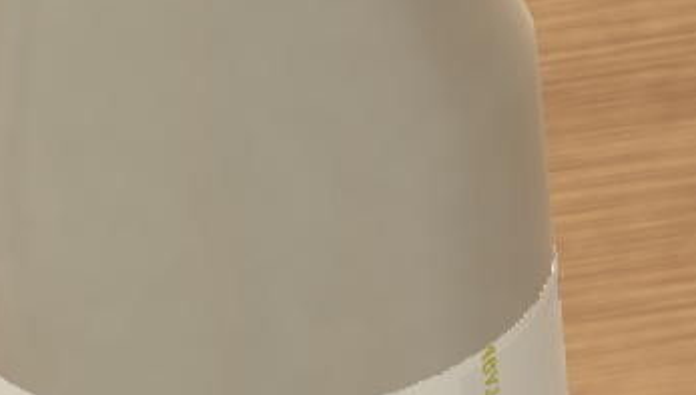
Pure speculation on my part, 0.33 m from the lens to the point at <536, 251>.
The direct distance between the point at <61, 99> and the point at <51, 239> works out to 0.014 m.
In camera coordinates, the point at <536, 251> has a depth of 0.417 m.
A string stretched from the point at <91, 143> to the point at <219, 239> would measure 0.015 m.
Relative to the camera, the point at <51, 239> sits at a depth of 0.4 m.
